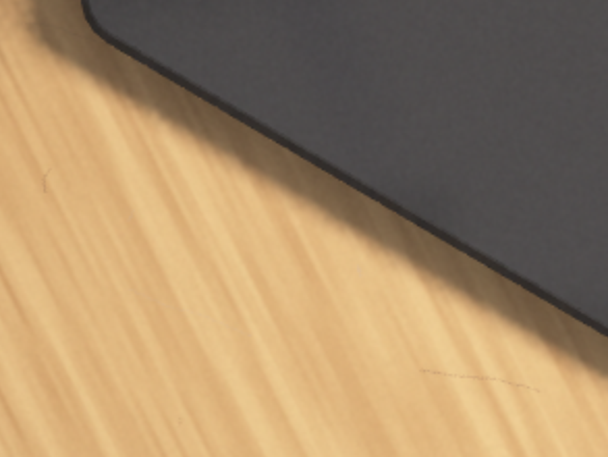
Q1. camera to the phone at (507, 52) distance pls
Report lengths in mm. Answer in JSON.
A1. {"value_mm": 220}

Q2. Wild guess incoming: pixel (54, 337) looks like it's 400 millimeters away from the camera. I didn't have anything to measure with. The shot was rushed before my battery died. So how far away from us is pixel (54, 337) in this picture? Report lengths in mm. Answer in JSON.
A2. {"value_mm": 236}

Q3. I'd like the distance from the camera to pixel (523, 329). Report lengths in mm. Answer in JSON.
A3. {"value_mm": 228}

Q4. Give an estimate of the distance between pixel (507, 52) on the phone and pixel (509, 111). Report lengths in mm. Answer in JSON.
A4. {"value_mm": 11}

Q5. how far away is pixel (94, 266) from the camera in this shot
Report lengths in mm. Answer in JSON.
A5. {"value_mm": 235}

